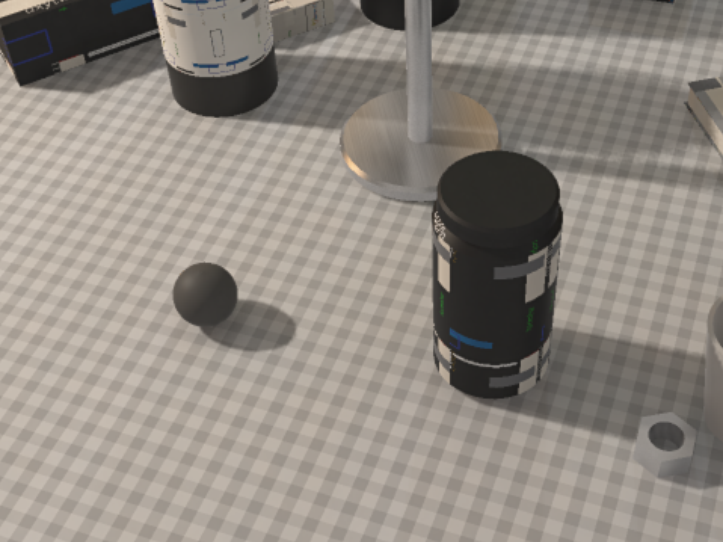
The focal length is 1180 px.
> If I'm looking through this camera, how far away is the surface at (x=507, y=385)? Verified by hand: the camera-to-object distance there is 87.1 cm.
87.1 cm
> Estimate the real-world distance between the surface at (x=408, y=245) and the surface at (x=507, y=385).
18.6 cm
